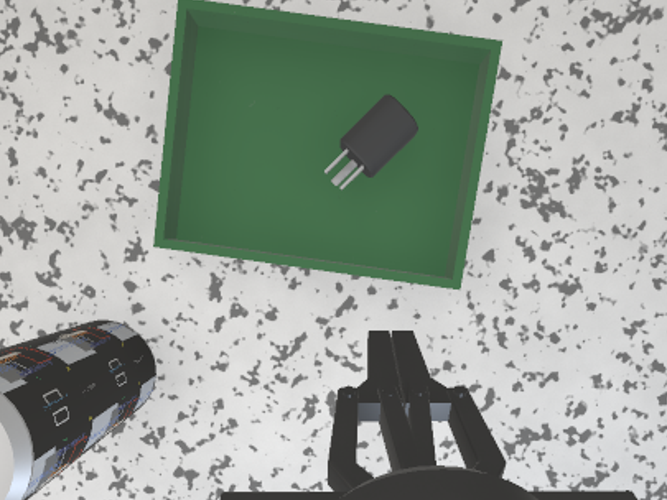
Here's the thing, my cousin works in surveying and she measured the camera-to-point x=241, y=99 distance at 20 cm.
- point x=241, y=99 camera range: 20 cm
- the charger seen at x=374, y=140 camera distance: 18 cm
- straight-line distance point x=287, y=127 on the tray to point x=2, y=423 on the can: 15 cm
